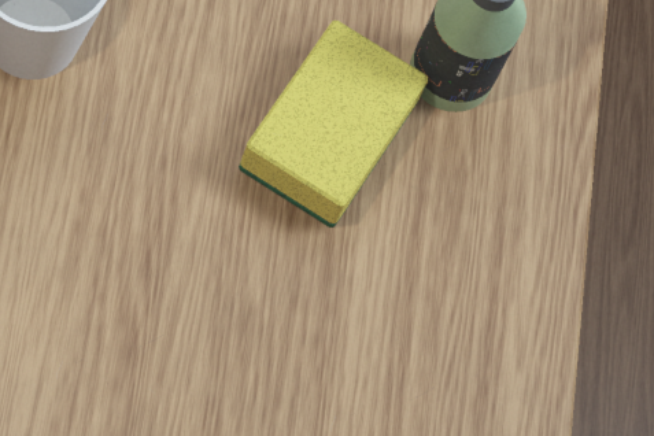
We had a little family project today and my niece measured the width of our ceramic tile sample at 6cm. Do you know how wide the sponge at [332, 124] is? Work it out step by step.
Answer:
Depth ≈ 170.8 cm
Endpoints: (283, 90), (382, 155)
Size in the image = √((382 - 283)² + (155 - 90)²) = 118 px
Focal length ≈ 2730 px
Physical size = depth · size in the image / focal length = 170.8 · 118 / 2730 = 7.4 cm
